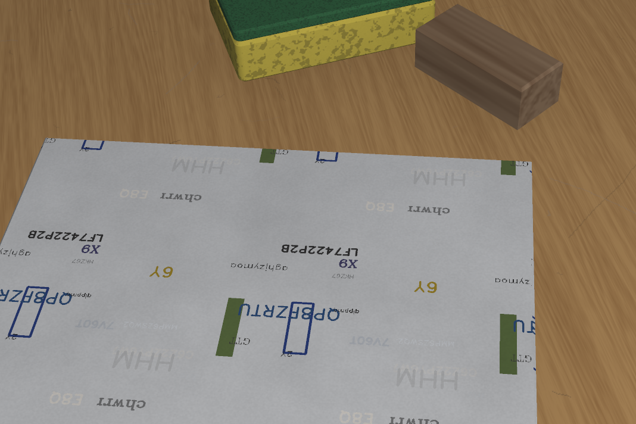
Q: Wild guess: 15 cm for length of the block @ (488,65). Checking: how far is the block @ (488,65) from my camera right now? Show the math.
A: True size ≈ 6.9 cm
Edges: (421, 25), (552, 104)
Apparent size = √((552 - 421)² + (104 - 25)²) = 153 px
Focal length ≈ 1120 px
Distance = focal length × true size / apparent size = 1120 × 6.9 / 153 = 50.5 cm
